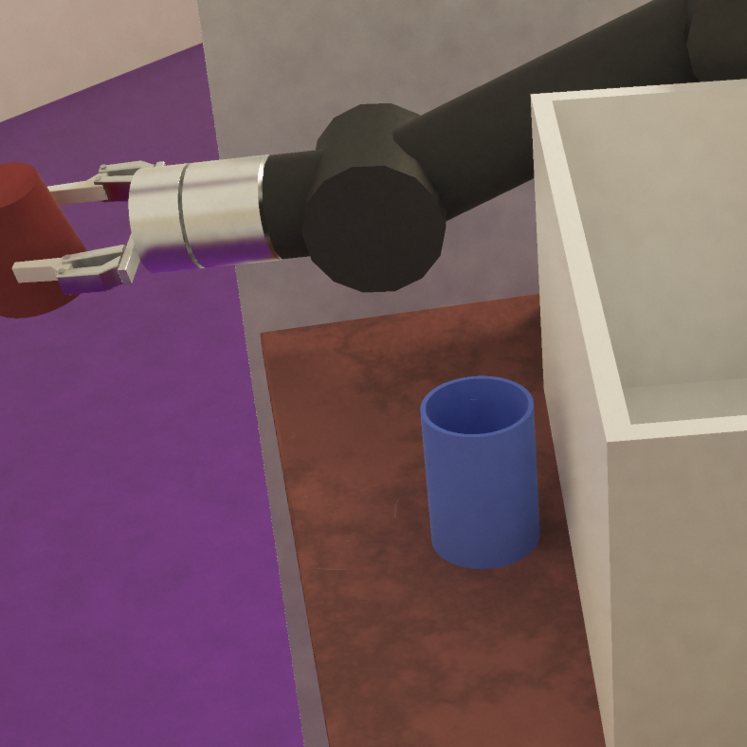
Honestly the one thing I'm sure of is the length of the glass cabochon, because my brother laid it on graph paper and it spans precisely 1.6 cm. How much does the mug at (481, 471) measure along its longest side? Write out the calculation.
Distance from the camera ≈ 109.6 cm
Endpoints: (474, 376), (486, 568)
Span in the image = sqrt((486 - 474)^2 + (568 - 376)^2) = 192 px
Focal length ≈ 1820 px
Physical span = distance from the camera * span in the image / focal length = 109.6 * 192 / 1820 = 11.6 cm
